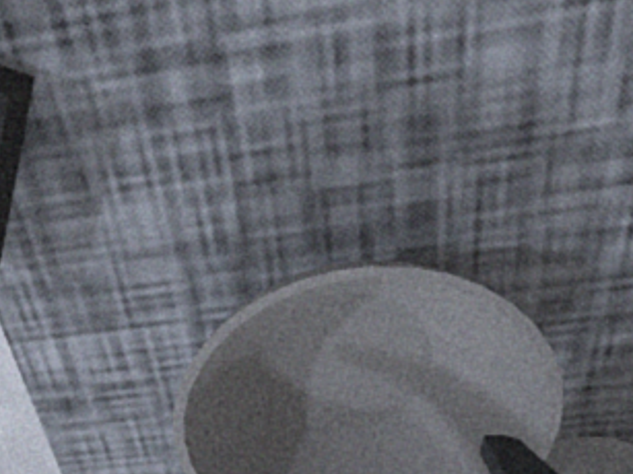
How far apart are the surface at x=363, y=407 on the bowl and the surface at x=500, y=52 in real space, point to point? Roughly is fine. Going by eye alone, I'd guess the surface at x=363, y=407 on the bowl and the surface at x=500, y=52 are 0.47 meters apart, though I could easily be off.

0.11 meters

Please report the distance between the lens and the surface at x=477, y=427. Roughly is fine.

0.2 meters

